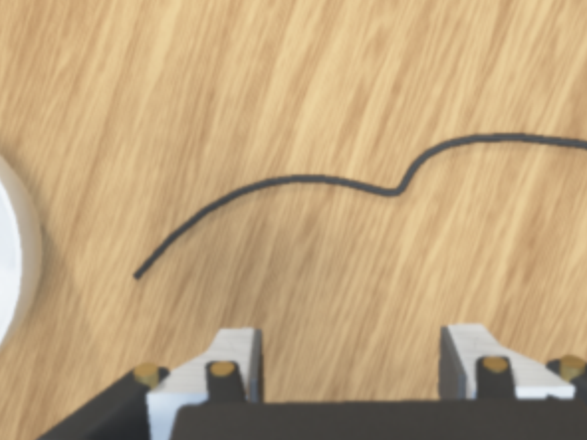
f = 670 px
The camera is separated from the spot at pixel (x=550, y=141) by 0.363 metres.
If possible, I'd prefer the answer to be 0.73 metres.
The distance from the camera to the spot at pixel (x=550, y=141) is 0.363 metres.
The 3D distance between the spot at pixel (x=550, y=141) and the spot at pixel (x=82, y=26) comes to 0.292 metres.
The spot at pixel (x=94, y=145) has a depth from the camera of 0.425 metres.
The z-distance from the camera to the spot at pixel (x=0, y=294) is 0.443 metres.
